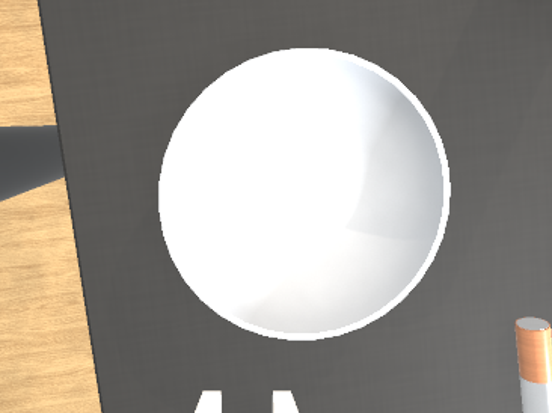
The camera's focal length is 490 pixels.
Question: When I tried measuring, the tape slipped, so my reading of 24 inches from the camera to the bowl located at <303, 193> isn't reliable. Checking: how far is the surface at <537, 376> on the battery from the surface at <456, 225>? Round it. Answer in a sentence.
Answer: I'd say 4 inches.

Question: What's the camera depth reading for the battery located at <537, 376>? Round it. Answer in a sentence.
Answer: I'd estimate 12 inches.

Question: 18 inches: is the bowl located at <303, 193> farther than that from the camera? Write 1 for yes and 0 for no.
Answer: 0

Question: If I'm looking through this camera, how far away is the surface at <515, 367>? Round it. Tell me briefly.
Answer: Roughly 12 inches from the viewpoint.

